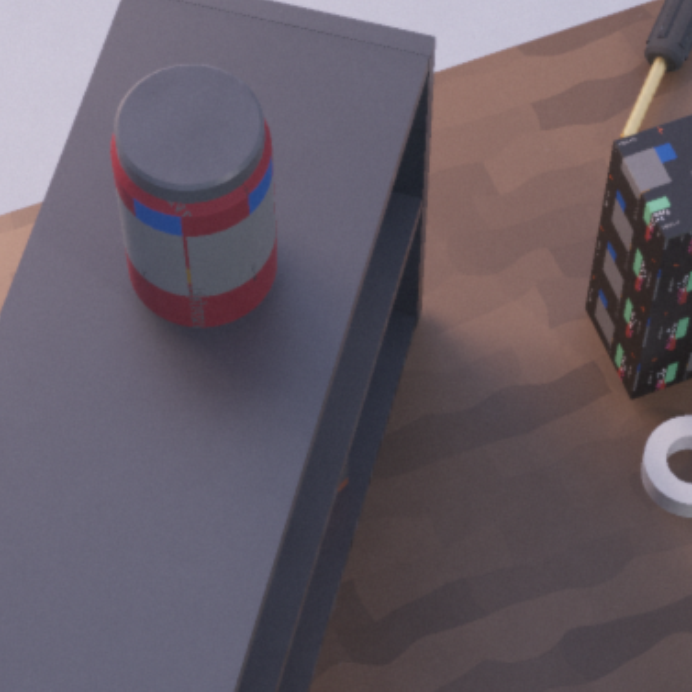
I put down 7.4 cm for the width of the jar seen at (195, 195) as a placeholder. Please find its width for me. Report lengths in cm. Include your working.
Distance ~ 115.9 cm
Opposite edges: (118, 199), (272, 191)
Apparent span = sqrt((272 - 118)**2 + (199 - 191)**2) = 154 px
Focal length ~ 2530 px
Real span = distance * apparent span / focal length = 115.9 * 154 / 2530 = 7.1 cm
